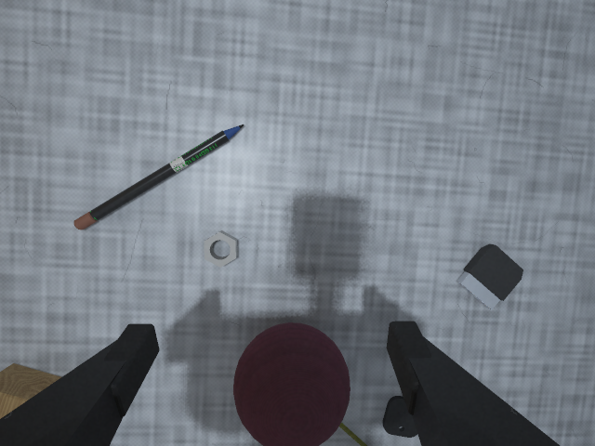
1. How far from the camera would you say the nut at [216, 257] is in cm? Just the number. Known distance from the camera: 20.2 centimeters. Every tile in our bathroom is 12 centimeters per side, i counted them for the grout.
20.2
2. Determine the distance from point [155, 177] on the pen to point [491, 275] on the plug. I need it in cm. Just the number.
22.7
